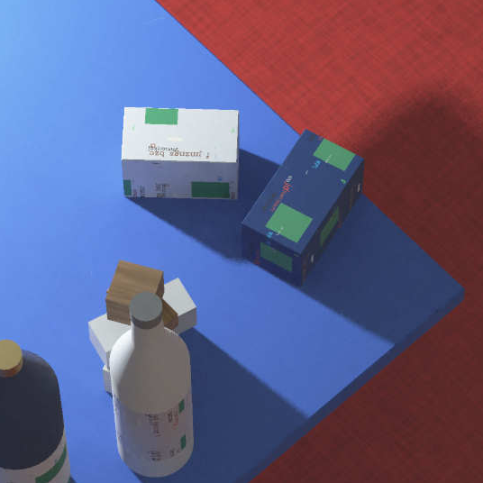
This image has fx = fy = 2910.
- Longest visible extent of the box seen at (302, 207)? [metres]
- 0.15 m.
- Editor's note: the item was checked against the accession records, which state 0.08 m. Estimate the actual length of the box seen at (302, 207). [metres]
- 0.08 m.
